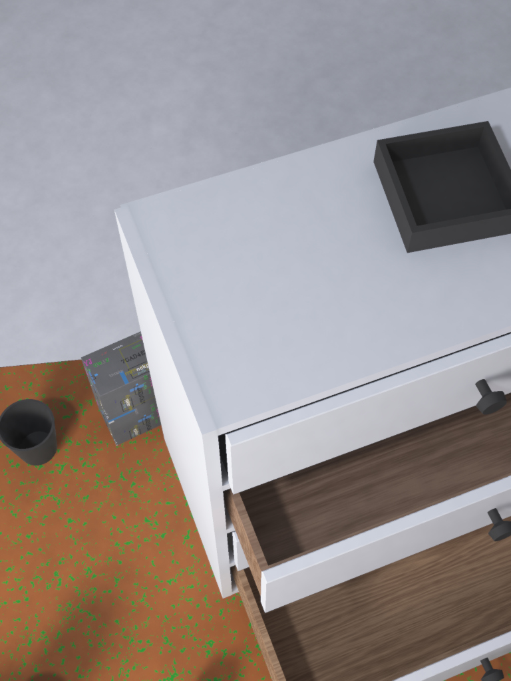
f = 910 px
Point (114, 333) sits 92 inches from the camera.
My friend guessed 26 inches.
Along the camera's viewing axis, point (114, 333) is 92 inches out.
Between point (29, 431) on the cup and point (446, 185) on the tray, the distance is 29 inches.
